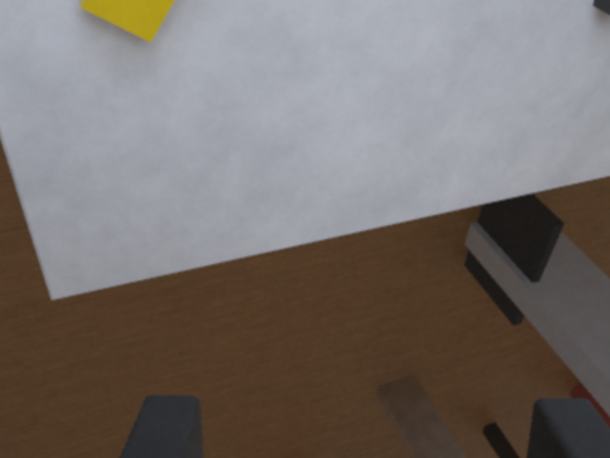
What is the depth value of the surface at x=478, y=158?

roughly 557 mm

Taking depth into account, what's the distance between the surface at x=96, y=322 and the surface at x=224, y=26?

roughly 1576 mm

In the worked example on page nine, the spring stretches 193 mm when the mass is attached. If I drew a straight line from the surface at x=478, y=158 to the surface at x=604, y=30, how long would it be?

roughly 145 mm

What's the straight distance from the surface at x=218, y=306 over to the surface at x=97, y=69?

roughly 1623 mm

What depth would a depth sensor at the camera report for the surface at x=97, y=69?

roughly 376 mm

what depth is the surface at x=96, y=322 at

roughly 1805 mm

